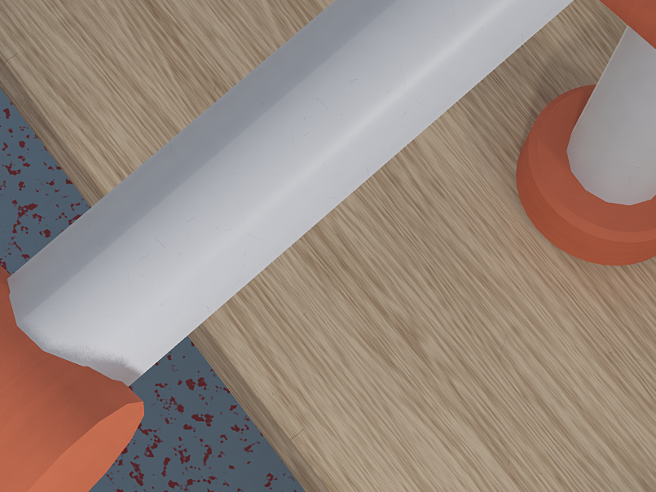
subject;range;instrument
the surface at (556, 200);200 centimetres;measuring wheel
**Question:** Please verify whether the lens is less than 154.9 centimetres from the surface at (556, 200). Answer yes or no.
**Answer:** no

